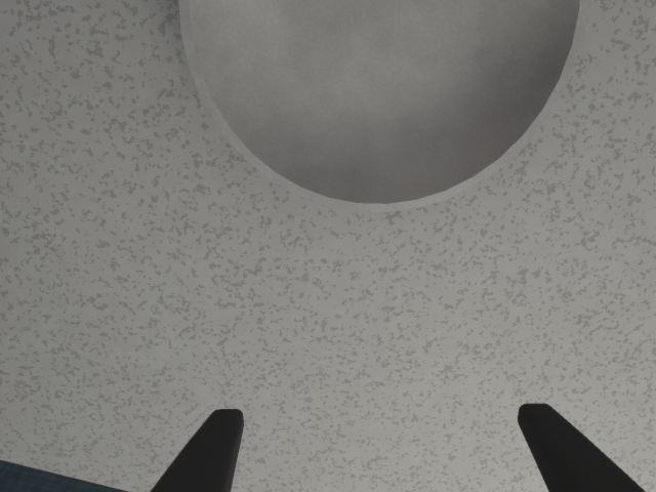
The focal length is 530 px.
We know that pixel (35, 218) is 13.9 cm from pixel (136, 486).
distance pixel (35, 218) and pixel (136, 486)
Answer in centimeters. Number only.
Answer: 13.9
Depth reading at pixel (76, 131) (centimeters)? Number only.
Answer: 18.9
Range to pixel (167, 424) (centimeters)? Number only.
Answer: 24.3
